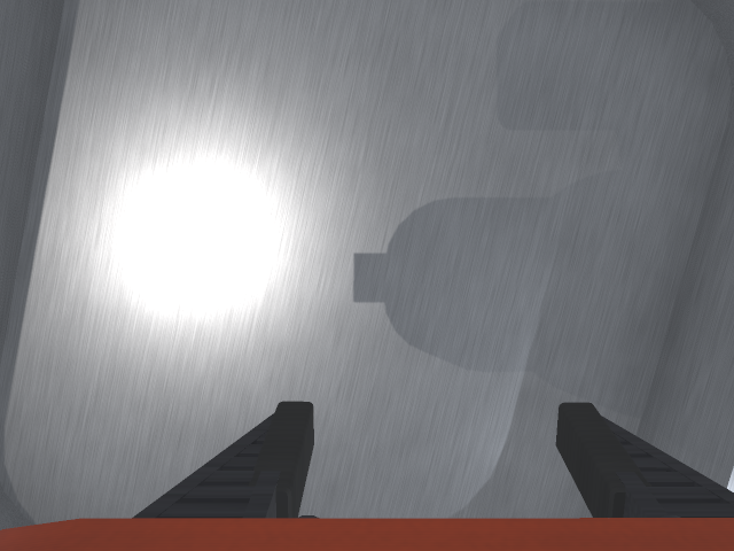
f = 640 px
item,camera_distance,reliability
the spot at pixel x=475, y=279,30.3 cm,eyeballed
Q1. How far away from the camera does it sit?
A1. 28.9 cm

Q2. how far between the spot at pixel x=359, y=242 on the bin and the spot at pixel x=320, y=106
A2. 6.1 cm

